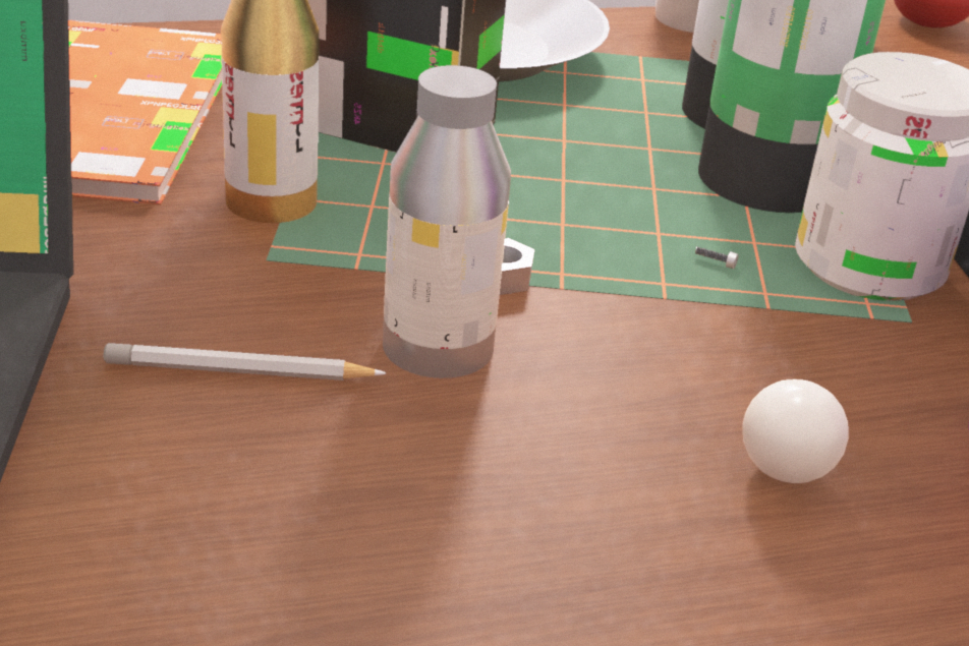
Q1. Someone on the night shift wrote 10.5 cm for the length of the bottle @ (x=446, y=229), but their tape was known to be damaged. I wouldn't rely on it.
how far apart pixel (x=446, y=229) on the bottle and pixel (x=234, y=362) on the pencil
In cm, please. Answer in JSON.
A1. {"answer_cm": 10.6}

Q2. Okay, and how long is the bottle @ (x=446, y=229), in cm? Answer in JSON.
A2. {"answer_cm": 12.9}

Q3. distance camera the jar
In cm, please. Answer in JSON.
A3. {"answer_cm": 61.7}

